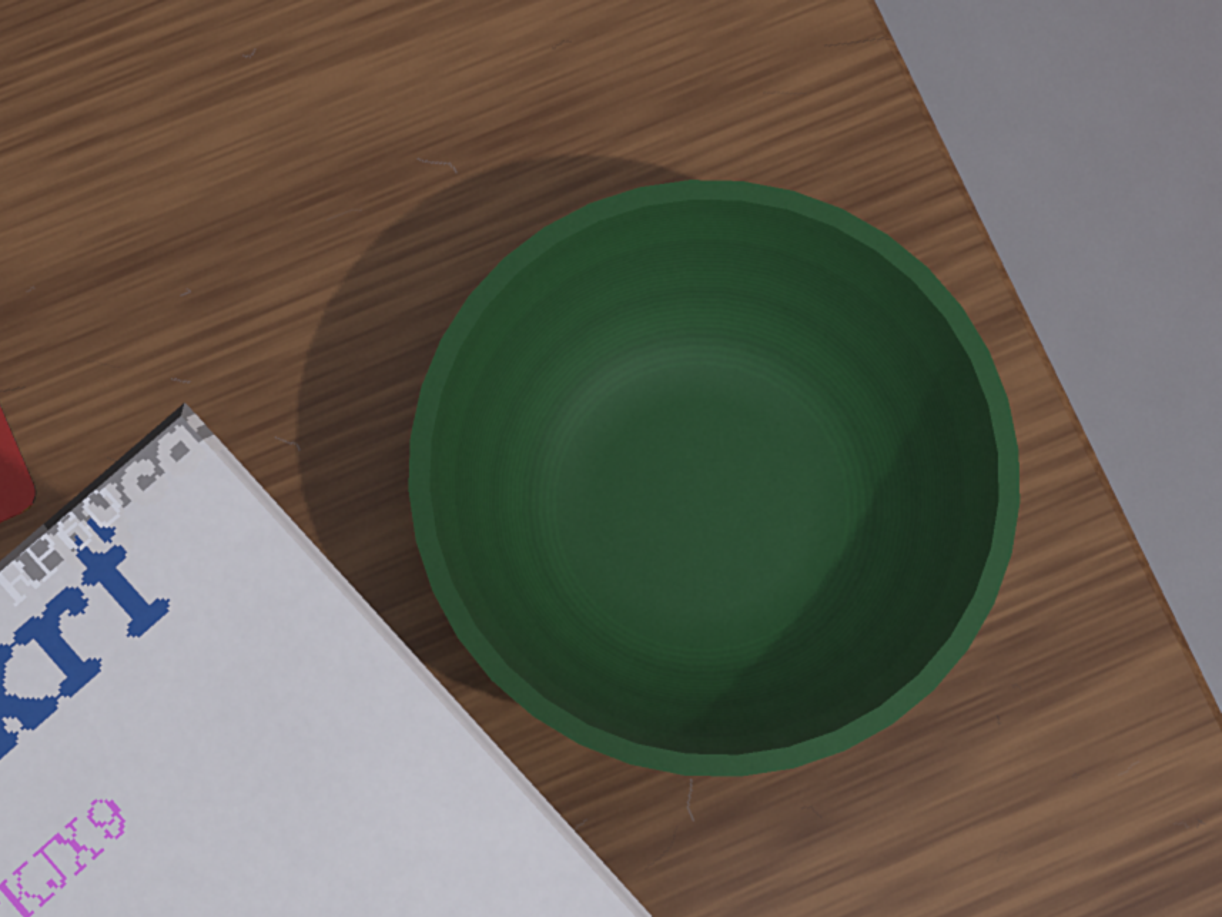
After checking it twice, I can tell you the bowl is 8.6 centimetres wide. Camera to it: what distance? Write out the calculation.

Physical size = 8.6 cm (as stated)
Endpoints: (410, 468), (1019, 488)
Apparent size = sqrt((1019 - 410)**2 + (488 - 468)**2) = 609 px
Focal length ~ 2070 px
Distance from the camera = focal length * physical size / apparent size = 2070 * 8.6 / 609 = 29.2 cm
